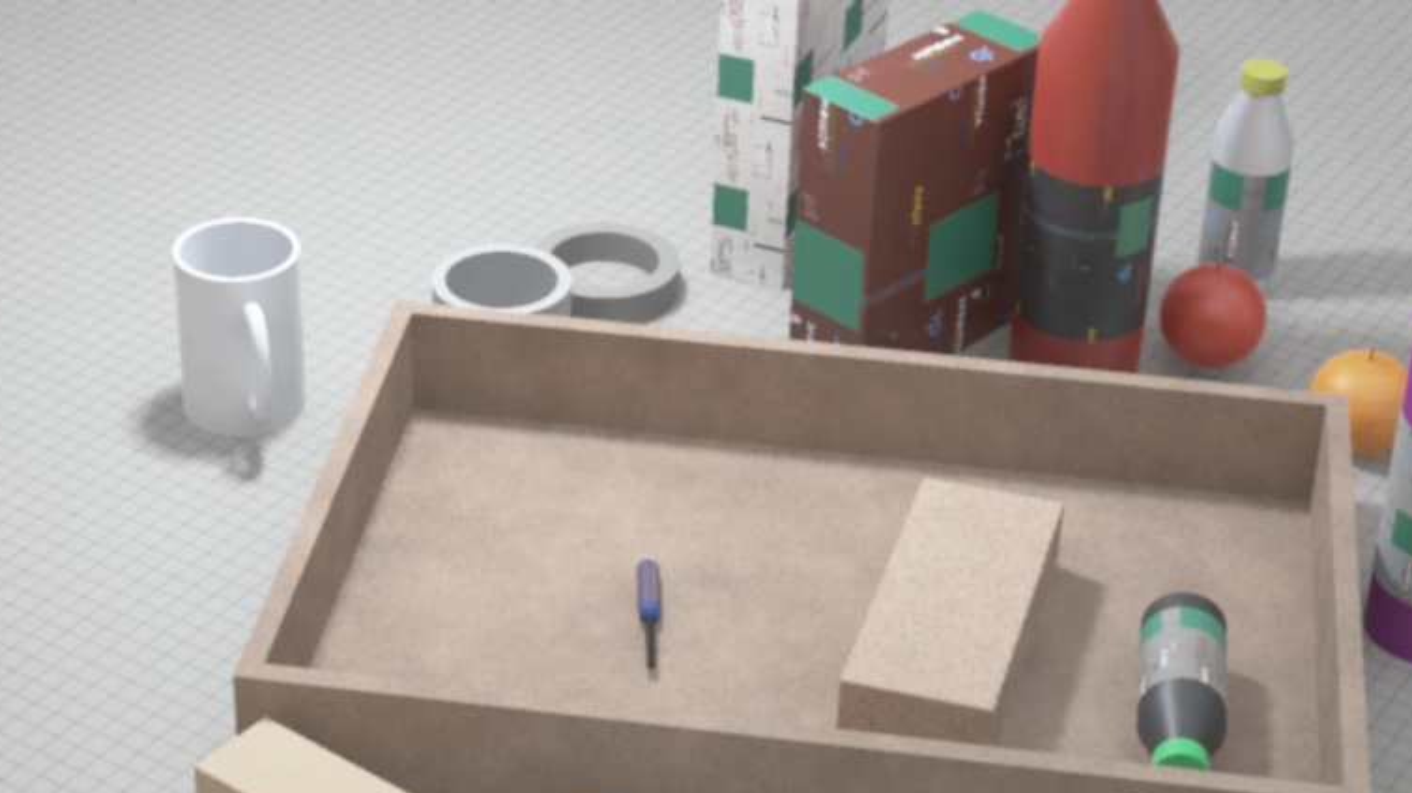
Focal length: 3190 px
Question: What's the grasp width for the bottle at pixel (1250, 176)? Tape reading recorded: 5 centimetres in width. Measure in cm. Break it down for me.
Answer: Physical span ~ 5.0 cm (your figure)
There's nothing to calculate: the width is 5.0 cm.
